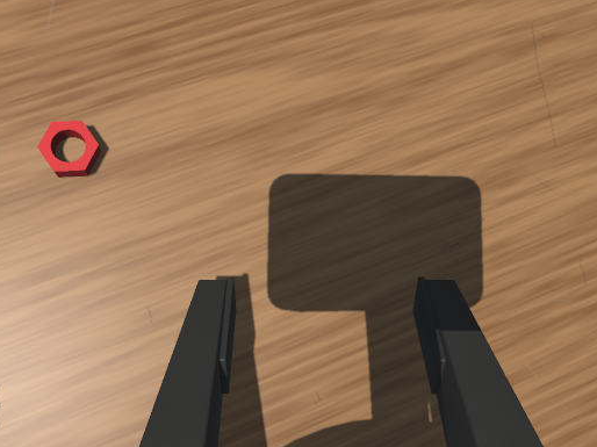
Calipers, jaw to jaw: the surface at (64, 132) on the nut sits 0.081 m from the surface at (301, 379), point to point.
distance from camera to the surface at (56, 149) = 0.146 m
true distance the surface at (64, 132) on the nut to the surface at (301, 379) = 0.081 m
